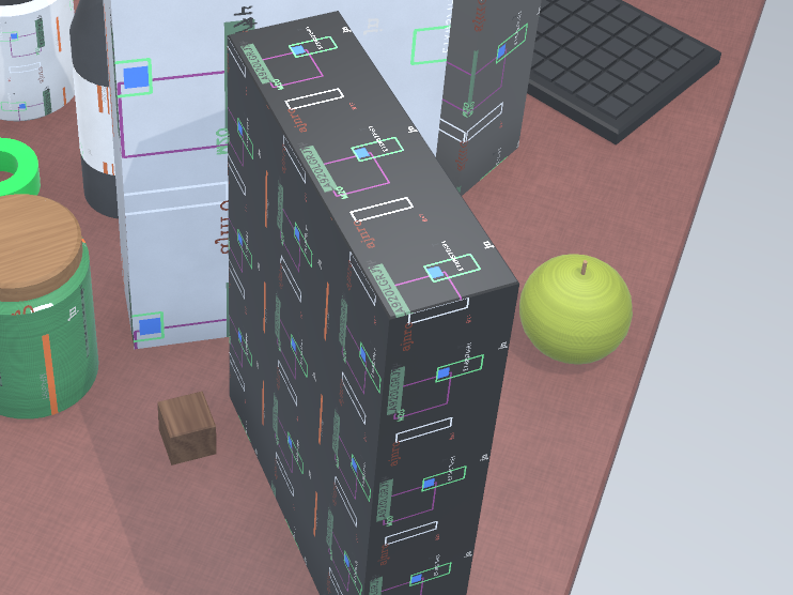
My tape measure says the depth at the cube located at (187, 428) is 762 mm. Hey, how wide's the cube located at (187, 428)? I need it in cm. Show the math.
Depth ≈ 76.2 cm, as given
Edge pixels: (160, 434), (213, 421)
Apparent span = √((213 − 160)² + (434 − 421)²) = 55 px
Focal length ≈ 1620 px
Real span = depth × apparent span ÷ focal length = 76.2 × 55 ÷ 1620 = 2.6 cm
